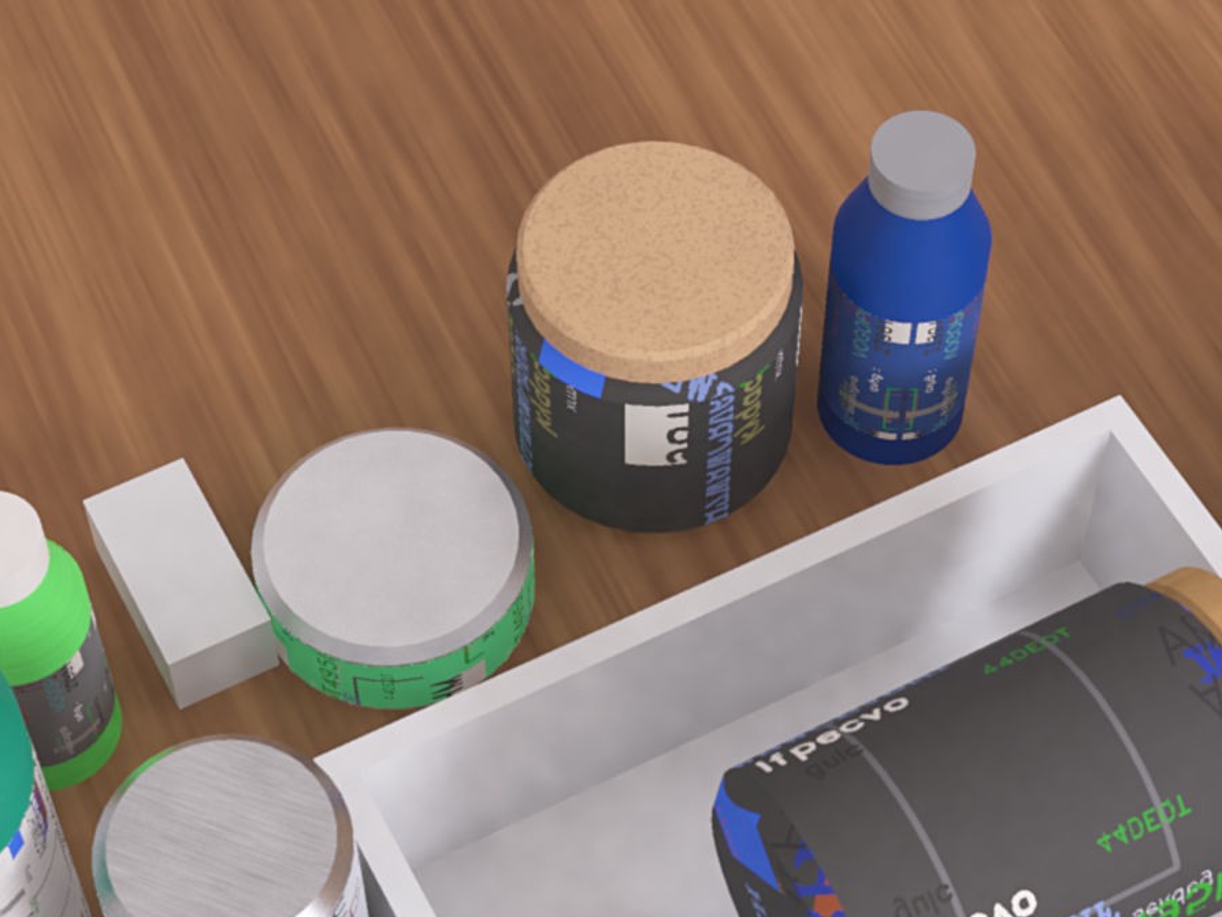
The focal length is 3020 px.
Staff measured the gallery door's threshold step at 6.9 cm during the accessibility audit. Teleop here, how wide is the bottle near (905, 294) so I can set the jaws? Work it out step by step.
Distance from the camera ~ 90.2 cm
Opposite edges: (828, 275), (981, 300)
Apparent size = sqrt((981 - 828)**2 + (300 - 275)**2) = 155 px
Physical size = distance from the camera * apparent size / focal length = 90.2 * 155 / 3020 = 4.6 cm
